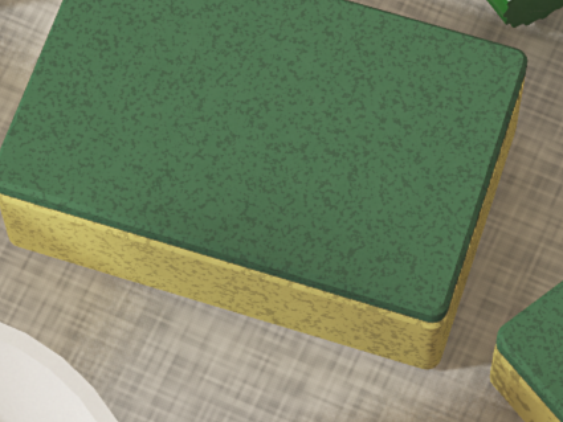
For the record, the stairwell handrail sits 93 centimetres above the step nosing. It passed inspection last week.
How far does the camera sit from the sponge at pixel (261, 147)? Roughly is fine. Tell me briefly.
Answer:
Close to 49 centimetres.
